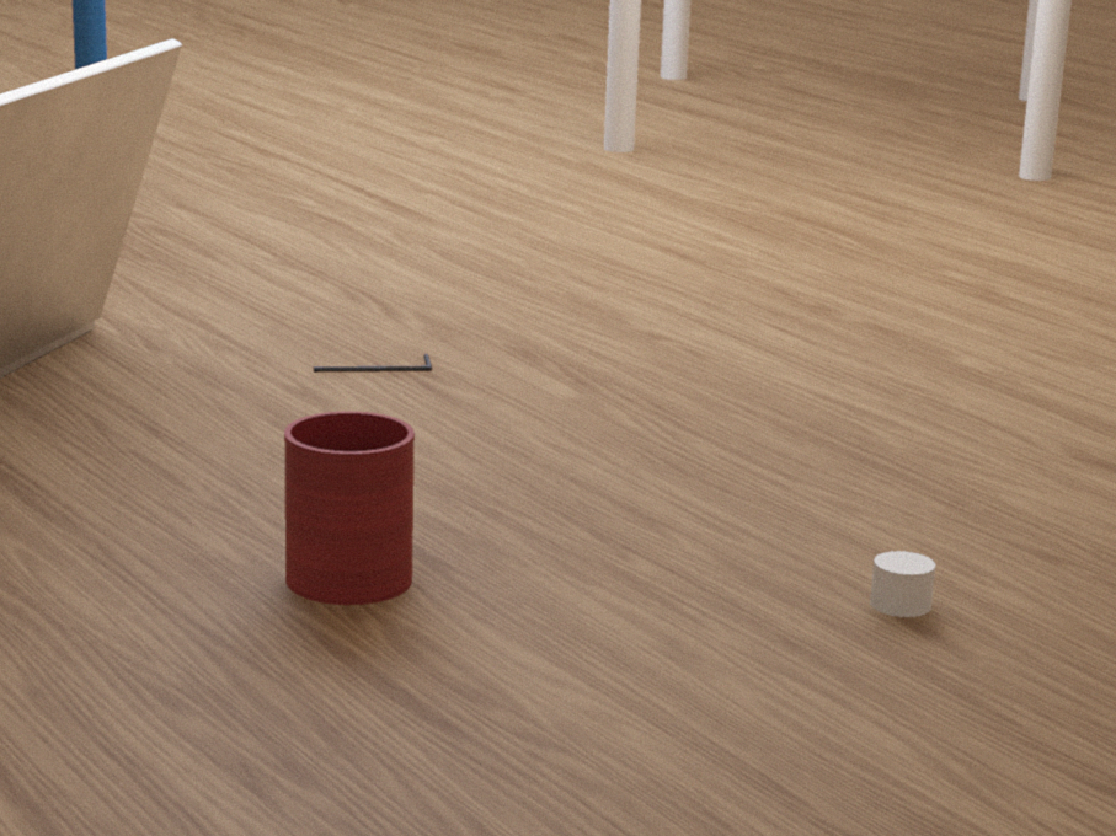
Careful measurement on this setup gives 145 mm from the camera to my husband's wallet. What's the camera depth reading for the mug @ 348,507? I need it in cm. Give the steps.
Real size: about 10.3 cm
Opposite edges: (349, 411), (349, 604)
Size in the image = 604 - 411 = 193 px
Focal length: about 2330 px
Distance = focal length * real size / size in the image = 2330 * 10.3 / 193 = 124.3 cm
